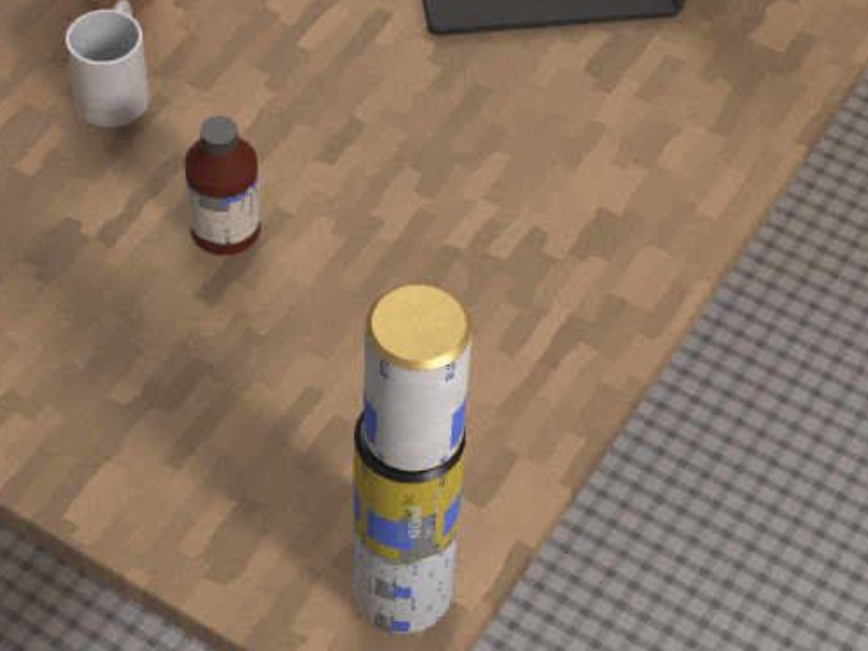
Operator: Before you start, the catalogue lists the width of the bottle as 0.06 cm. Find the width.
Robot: 0.06 cm can't be right. It looks like about 0.06 m.
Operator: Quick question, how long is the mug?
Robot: Around 0.1 m
